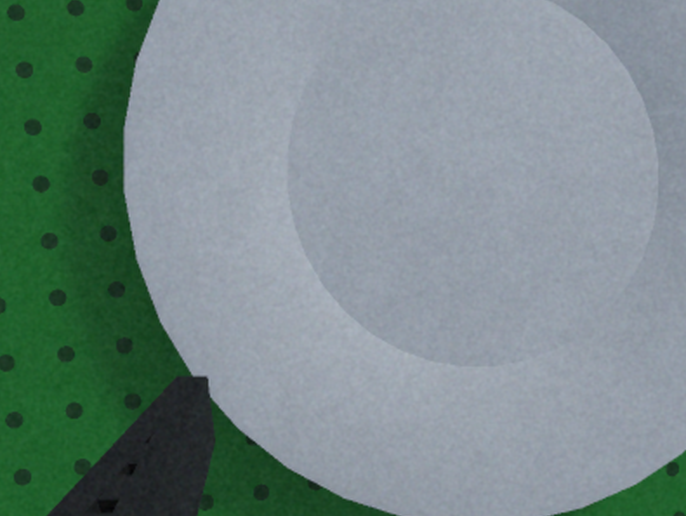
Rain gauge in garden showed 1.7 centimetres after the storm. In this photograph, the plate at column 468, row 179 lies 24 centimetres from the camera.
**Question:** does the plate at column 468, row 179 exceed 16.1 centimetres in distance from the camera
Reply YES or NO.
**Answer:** YES

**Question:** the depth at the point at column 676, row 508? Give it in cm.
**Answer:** 24.9 centimetres

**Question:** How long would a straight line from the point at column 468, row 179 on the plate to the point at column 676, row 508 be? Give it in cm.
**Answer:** 16.3 centimetres

